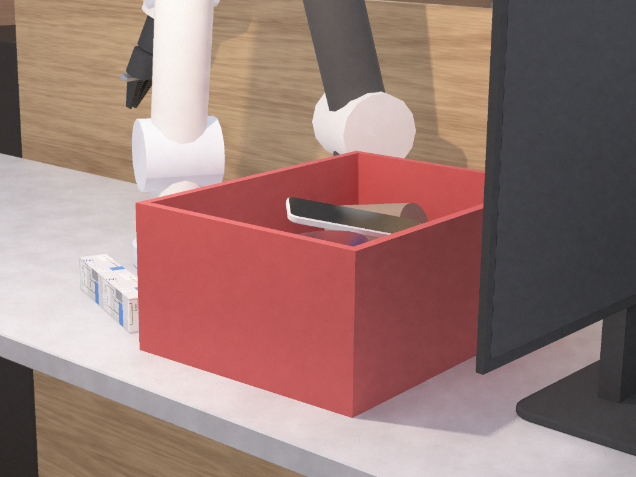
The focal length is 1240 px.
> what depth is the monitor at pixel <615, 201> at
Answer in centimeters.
113.2 centimetres
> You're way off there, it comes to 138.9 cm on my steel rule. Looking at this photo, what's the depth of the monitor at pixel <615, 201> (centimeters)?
138.9 centimetres
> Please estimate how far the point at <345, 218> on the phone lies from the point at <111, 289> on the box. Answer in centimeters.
37.7 centimetres
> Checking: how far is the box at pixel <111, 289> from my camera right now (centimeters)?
183.8 centimetres
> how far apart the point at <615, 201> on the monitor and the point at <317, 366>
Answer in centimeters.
40.8 centimetres
